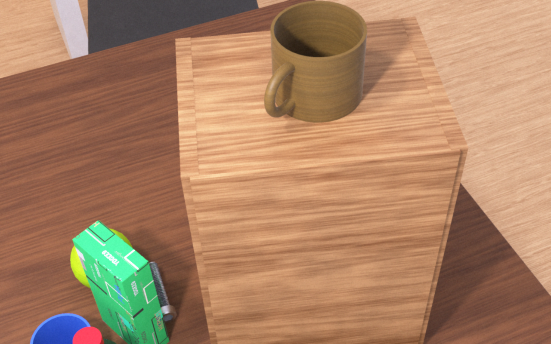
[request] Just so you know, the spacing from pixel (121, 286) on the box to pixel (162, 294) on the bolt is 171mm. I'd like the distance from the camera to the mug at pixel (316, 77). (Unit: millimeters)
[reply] 664
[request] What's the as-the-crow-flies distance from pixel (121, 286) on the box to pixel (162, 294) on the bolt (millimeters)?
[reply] 171
